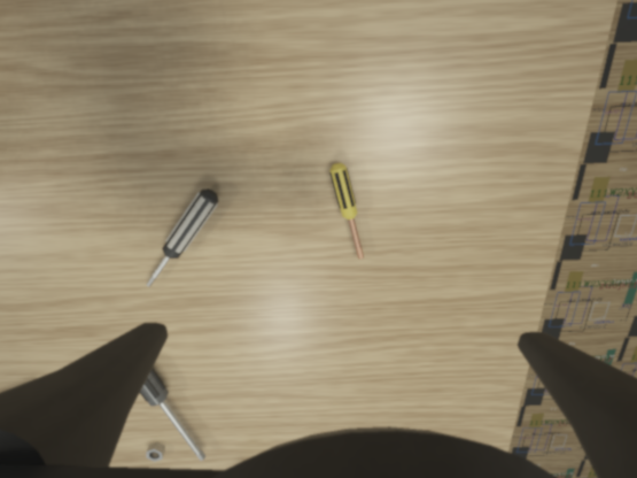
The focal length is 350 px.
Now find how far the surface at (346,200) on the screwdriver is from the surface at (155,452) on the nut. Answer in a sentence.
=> As the crow flies, the surface at (155,452) on the nut to the surface at (346,200) on the screwdriver is 33 cm.
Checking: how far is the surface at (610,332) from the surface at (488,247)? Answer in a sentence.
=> The direct distance between the surface at (610,332) and the surface at (488,247) works out to 138 cm.
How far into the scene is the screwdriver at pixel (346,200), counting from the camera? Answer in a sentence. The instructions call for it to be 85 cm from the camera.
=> Relative to the camera, the screwdriver at pixel (346,200) sits at a depth of 26 cm.
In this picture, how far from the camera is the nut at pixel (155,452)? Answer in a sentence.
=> Relative to the camera, the nut at pixel (155,452) sits at a depth of 36 cm.
